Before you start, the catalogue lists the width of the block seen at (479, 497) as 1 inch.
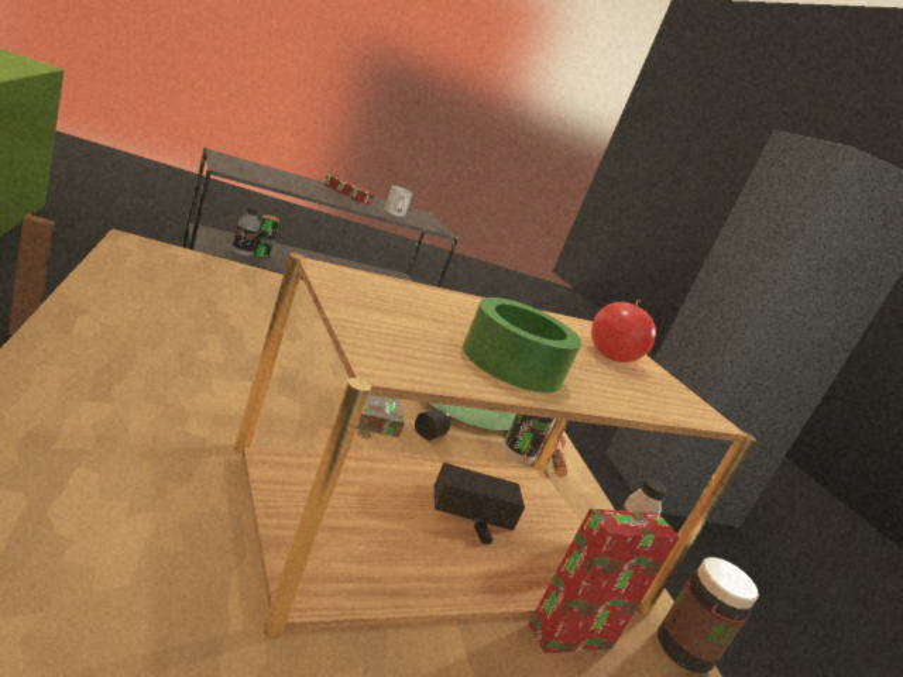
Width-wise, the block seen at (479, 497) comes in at 1 inch.
